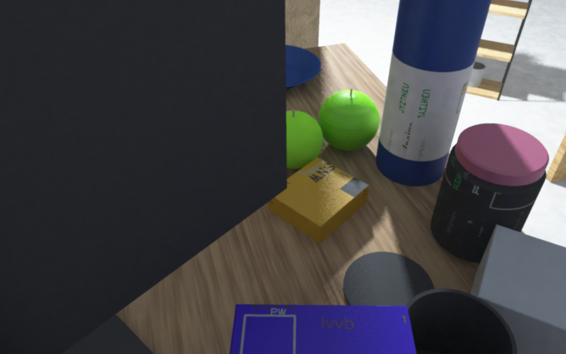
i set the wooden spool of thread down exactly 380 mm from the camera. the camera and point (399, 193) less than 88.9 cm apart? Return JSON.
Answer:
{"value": true}
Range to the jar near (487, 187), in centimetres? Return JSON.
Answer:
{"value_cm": 41.1}
